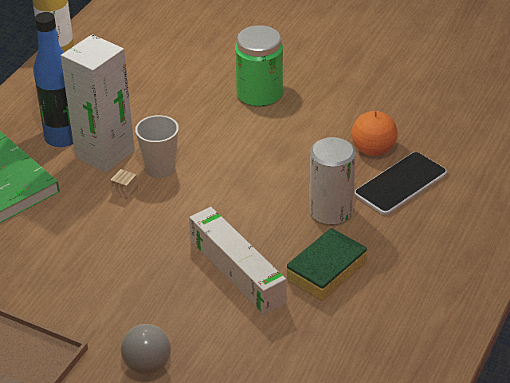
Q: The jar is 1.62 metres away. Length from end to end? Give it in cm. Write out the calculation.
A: Depth = 162.0 cm (as stated)
Edge pixels: (258, 25), (258, 105)
Size in the image = 105 - 25 = 80 px
Focal length ~ 1250 px
Physical size = depth * size in the image / focal length = 162.0 * 80 / 1250 = 10.4 cm
